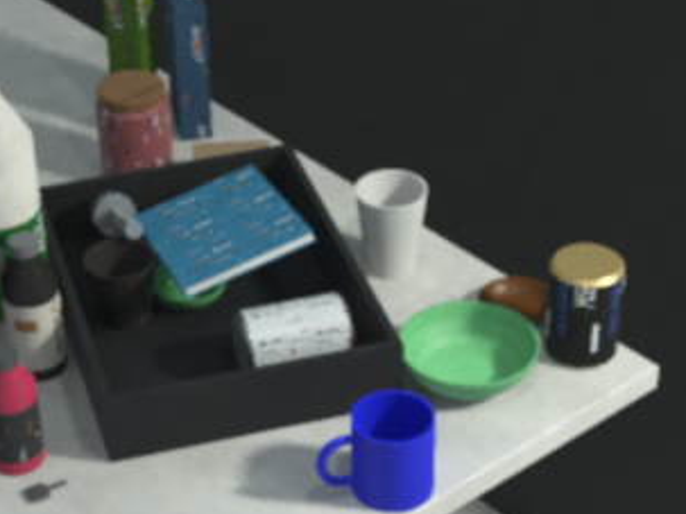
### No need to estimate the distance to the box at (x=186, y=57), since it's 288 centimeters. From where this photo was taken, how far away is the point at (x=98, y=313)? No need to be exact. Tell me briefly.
259 centimeters from the camera.

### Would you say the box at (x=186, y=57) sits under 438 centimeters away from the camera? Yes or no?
Yes

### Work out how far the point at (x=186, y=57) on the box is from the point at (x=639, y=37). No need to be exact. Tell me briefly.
66 centimeters

